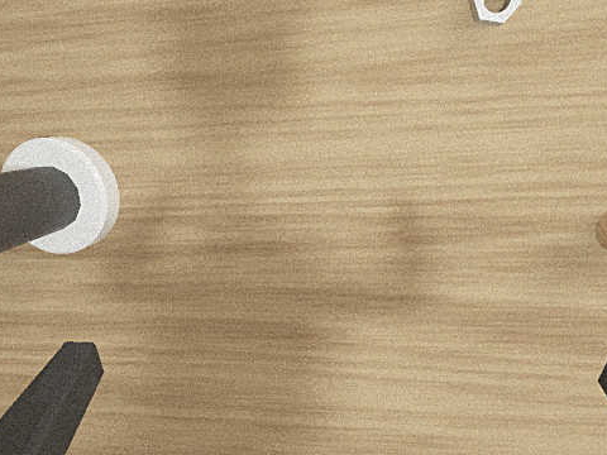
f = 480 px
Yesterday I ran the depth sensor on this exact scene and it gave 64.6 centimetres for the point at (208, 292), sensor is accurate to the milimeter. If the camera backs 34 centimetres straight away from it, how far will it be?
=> 98.6 centimetres
